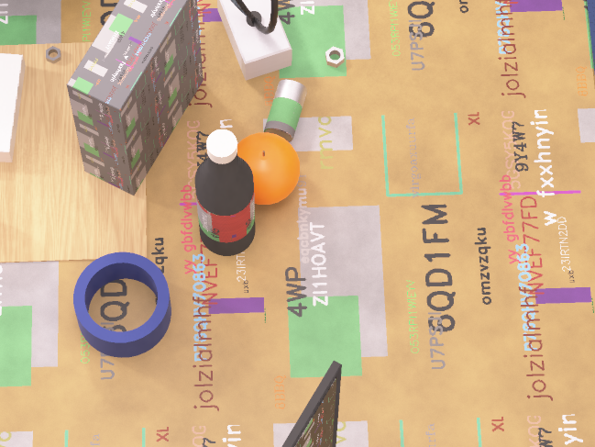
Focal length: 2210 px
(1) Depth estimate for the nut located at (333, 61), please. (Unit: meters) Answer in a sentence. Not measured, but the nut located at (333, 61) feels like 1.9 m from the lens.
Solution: The nut located at (333, 61) has a depth from the camera of 2.45 m.
